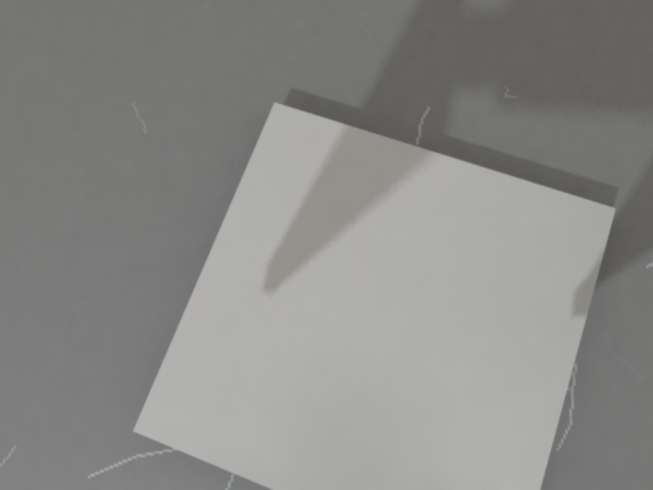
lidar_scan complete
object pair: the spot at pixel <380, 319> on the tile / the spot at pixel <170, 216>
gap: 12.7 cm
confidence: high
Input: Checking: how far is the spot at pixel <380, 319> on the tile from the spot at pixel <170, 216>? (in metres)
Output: 0.127 m
